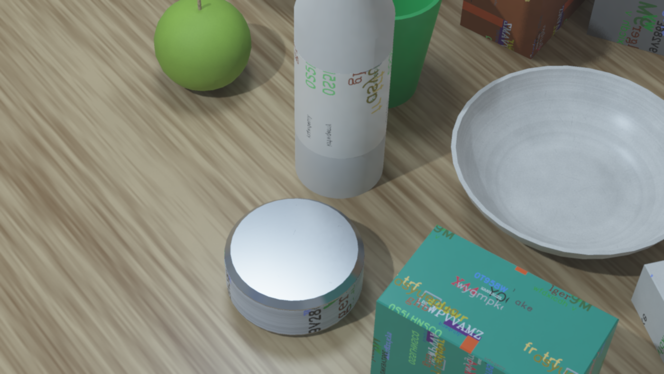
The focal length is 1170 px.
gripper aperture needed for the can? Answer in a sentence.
That'd be about 8.3 cm.
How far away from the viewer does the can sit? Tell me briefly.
About 69.9 cm from the camera.
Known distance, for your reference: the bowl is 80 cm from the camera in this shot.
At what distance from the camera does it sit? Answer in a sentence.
That's 80 cm.
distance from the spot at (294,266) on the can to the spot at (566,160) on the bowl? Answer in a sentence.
I get 21.8 cm.
